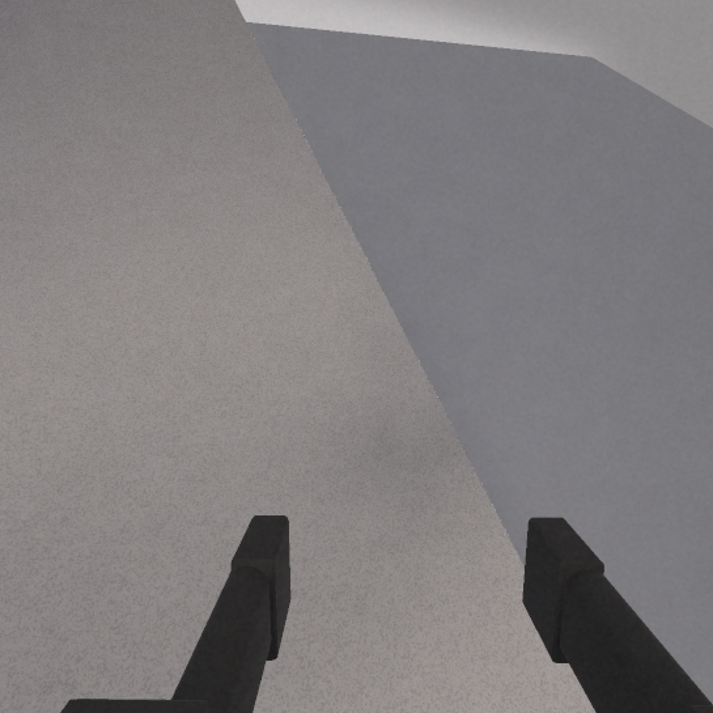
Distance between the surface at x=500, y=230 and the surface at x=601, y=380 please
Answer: 913 millimetres
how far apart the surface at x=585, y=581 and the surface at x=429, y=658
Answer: 243 millimetres
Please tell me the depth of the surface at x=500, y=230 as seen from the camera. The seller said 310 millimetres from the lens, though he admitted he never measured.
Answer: 2080 millimetres
